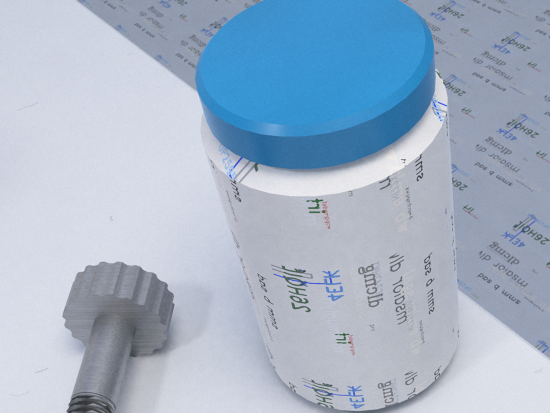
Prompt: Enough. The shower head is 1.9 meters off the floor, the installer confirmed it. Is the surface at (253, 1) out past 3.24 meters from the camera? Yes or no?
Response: No

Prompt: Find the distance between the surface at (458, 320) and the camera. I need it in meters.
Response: 0.314 meters

